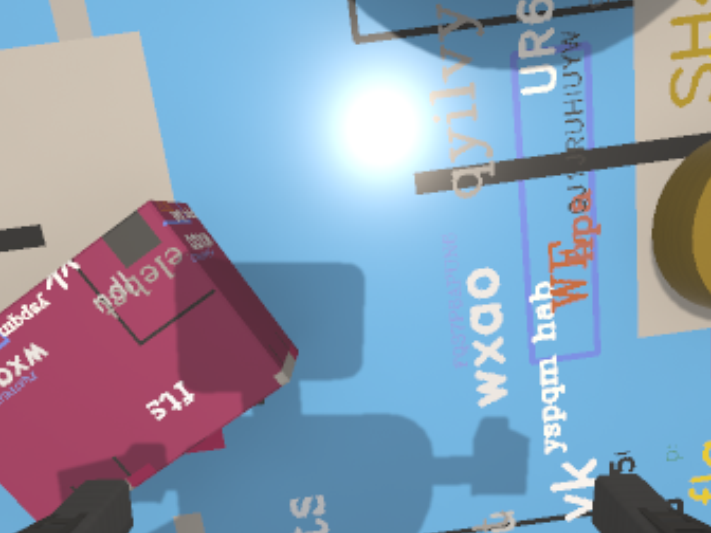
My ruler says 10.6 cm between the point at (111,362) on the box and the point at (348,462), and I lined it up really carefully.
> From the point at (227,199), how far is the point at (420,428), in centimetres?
It comes to 12.4 cm.
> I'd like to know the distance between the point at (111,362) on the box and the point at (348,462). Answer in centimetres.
The answer is 10.6 cm.
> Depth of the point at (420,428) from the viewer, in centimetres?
That's 20.7 cm.
